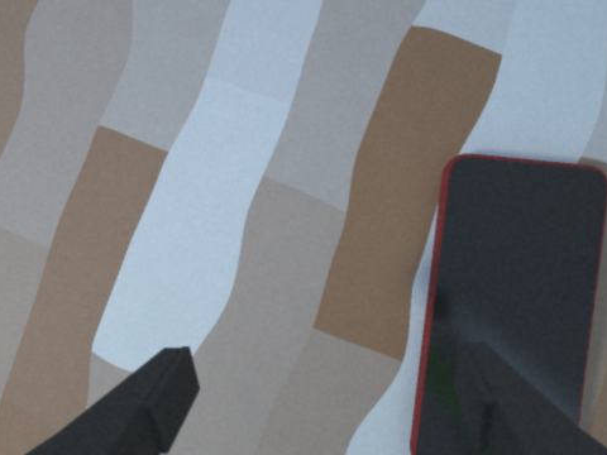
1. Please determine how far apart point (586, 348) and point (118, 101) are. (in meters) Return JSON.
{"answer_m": 0.243}
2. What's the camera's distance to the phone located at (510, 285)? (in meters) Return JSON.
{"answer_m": 0.141}
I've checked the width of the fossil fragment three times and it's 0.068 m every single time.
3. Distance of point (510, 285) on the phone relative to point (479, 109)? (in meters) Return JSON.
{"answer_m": 0.08}
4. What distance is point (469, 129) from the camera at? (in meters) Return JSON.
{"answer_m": 0.15}
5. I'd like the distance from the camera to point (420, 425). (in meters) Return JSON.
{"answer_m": 0.148}
